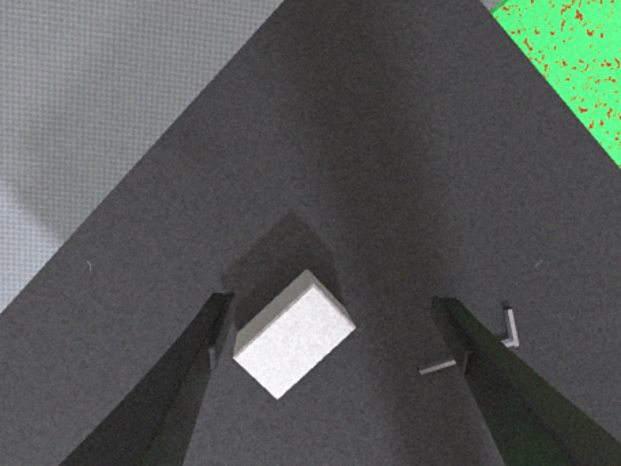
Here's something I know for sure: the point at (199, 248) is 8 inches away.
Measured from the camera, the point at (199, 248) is 8 inches away.
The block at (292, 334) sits 7.2 inches from the camera.
